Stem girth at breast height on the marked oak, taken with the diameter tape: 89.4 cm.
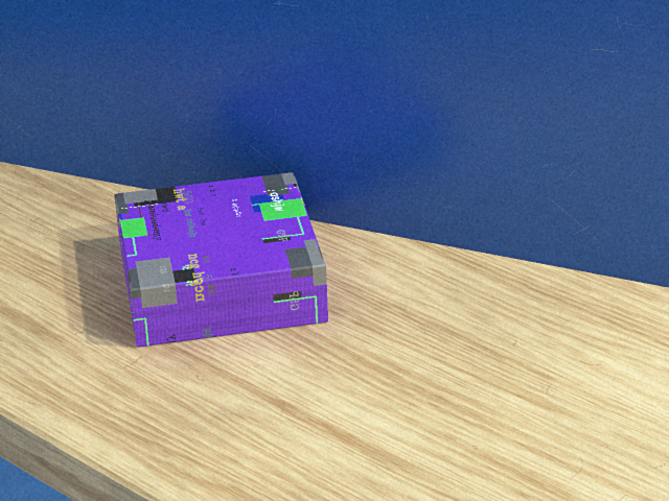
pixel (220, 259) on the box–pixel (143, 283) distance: 3.8 cm
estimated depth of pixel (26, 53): 93.3 cm
